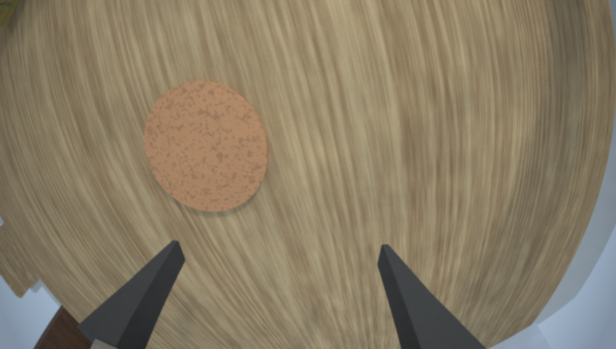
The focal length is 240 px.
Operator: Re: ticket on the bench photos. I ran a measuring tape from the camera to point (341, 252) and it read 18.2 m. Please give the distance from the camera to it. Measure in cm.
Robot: It looks closer to 18.2 cm, so I'd double-check that 18.2 m.
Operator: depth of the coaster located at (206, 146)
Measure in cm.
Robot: Approximately 14.2 cm
